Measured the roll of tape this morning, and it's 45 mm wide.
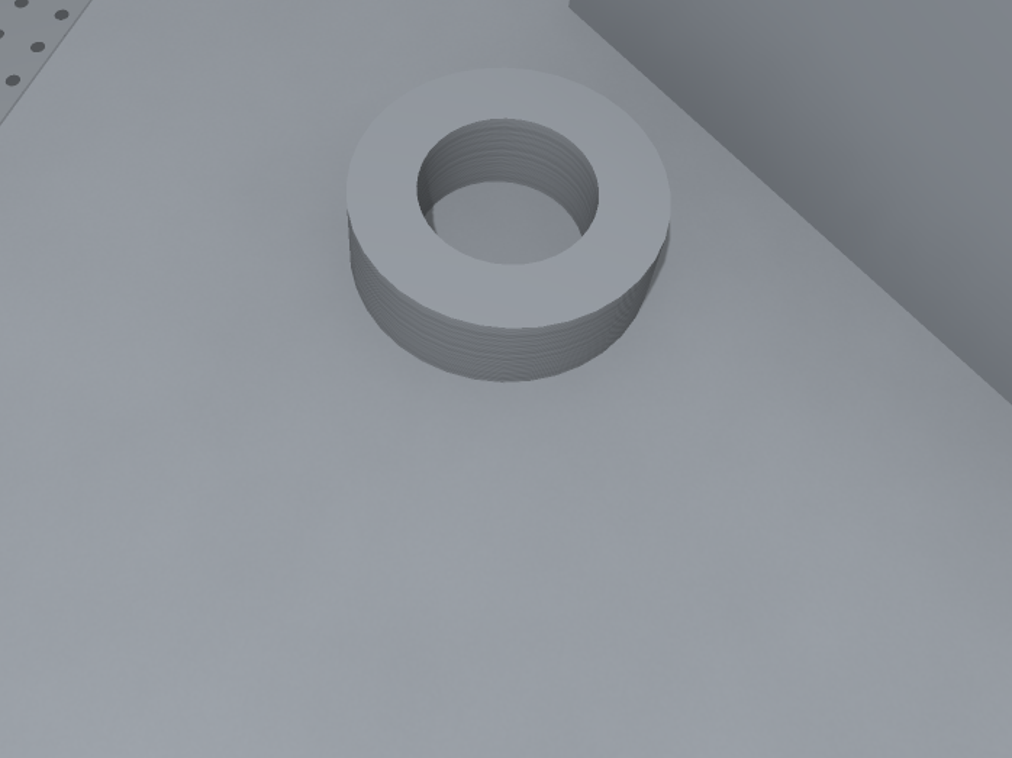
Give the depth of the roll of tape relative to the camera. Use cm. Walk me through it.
True span = 4.5 cm (your figure)
Edge pixels: (348, 225), (667, 225)
Span in the image = 667 − 348 = 319 px
Focal length ≈ 1180 px
Depth = focal length × true span ÷ span in the image = 1180 × 4.5 ÷ 319 = 16.6 cm
